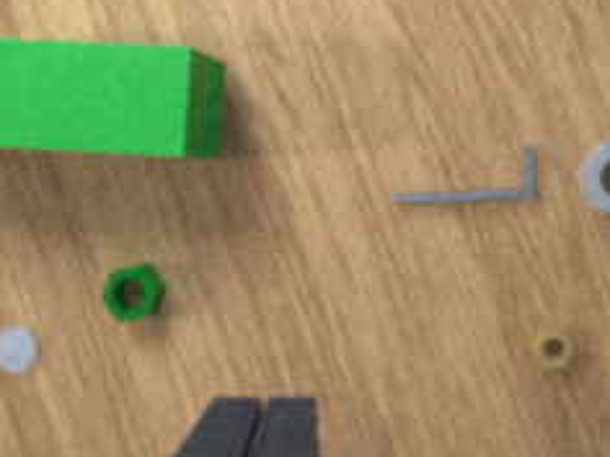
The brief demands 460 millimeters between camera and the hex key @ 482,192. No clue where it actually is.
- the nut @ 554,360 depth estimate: 368 millimeters
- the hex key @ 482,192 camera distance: 371 millimeters
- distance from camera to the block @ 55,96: 361 millimeters
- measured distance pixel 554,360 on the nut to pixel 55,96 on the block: 260 millimeters
